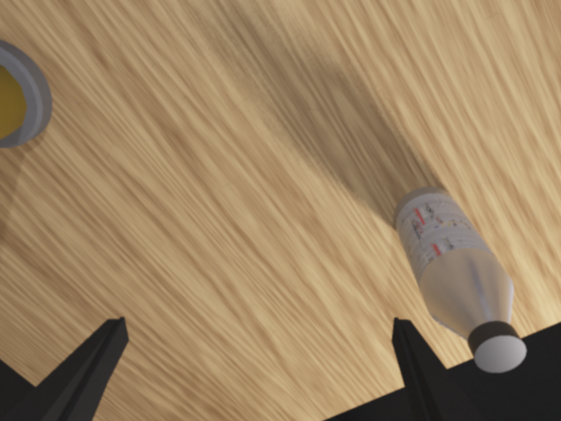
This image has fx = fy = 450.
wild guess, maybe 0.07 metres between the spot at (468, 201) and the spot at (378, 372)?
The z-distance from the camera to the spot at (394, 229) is 0.44 metres.
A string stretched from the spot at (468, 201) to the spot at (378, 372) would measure 0.23 metres.
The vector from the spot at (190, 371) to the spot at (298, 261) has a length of 0.2 metres.
